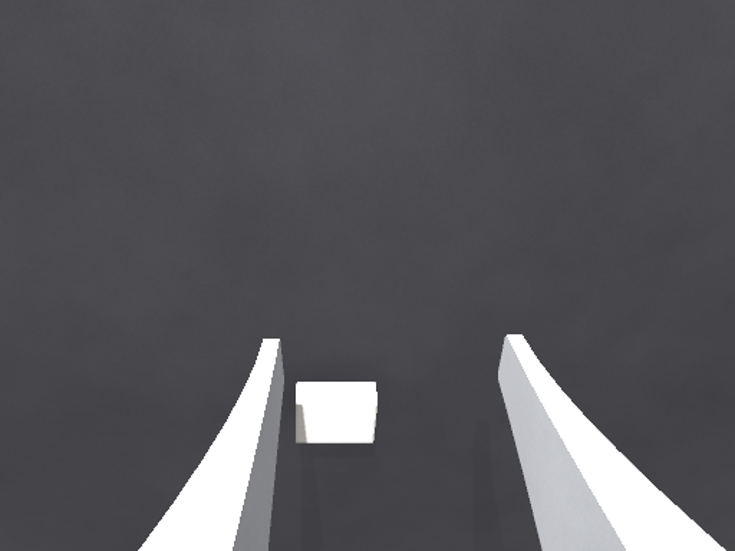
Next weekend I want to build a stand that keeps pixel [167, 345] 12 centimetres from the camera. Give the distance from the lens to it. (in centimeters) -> 19.1
